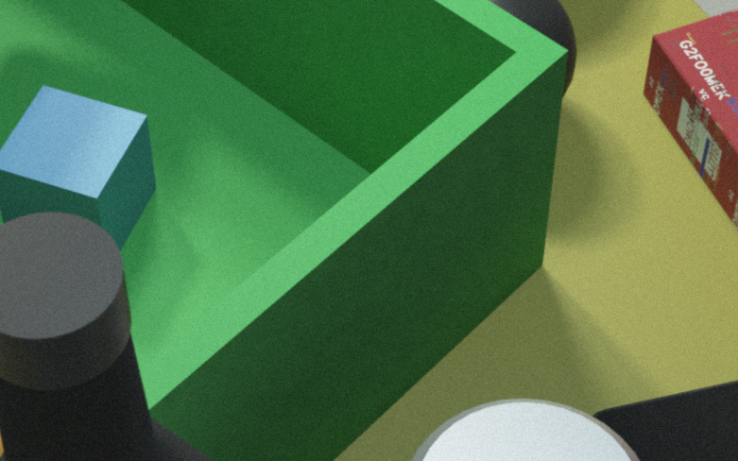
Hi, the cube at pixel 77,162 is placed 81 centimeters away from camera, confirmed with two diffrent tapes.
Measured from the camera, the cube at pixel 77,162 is 81 centimeters away.
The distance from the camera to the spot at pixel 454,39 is 76 centimeters.
